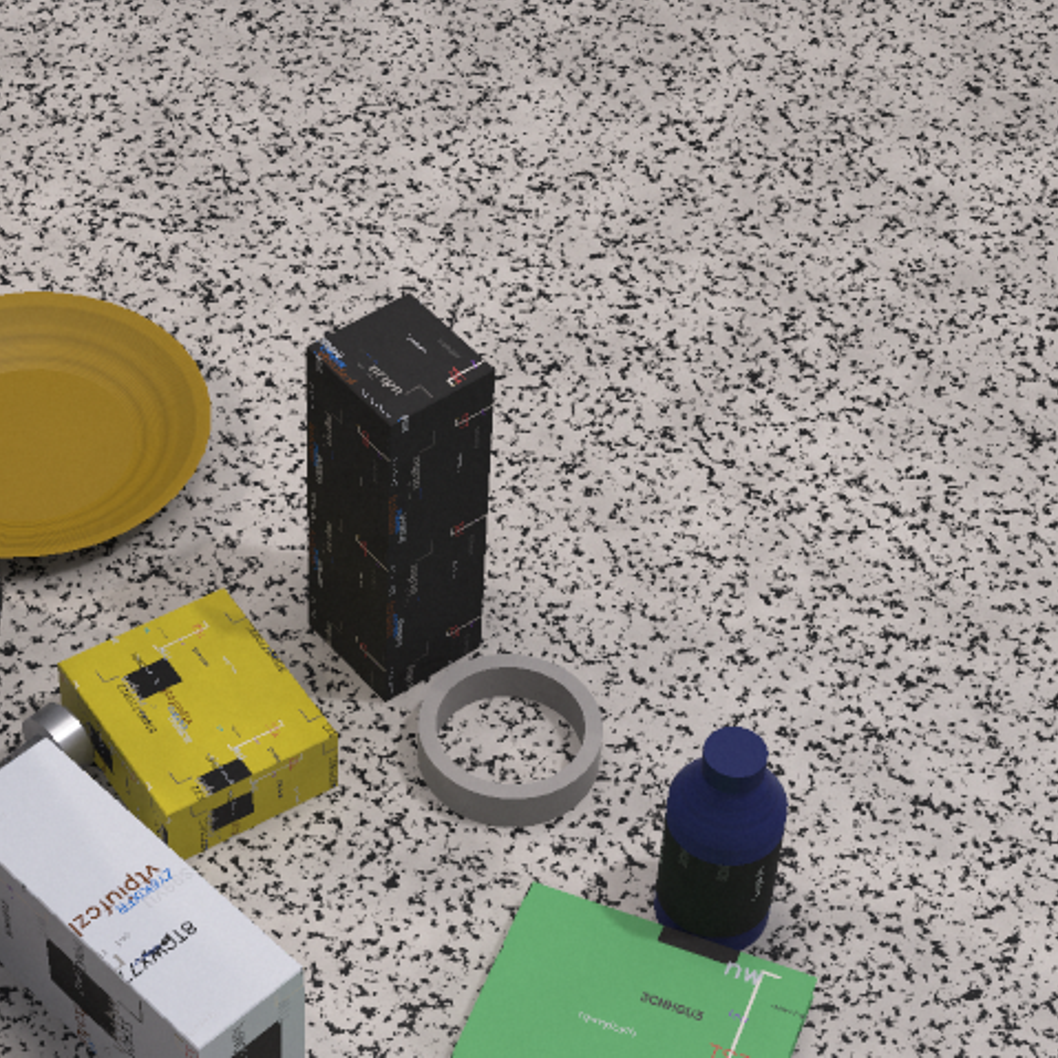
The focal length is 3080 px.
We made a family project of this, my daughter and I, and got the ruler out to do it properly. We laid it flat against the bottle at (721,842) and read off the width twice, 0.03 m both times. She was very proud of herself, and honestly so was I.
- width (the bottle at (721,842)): 0.03 m
